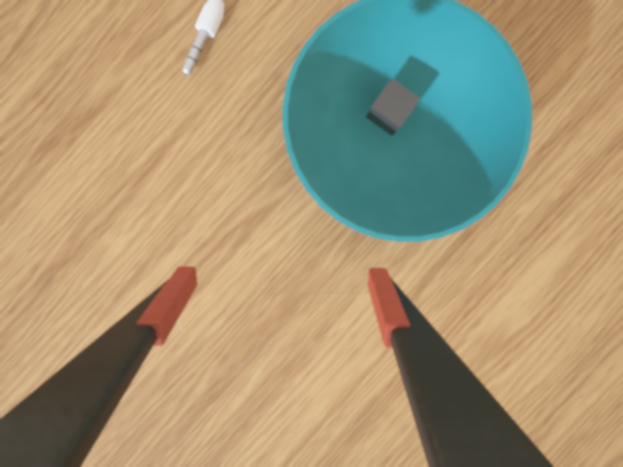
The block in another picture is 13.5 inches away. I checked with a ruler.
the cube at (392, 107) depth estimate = 9.1 inches.
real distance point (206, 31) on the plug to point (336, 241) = 6.3 inches.
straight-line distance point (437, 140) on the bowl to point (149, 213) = 7.8 inches.
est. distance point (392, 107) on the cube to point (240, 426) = 9 inches.
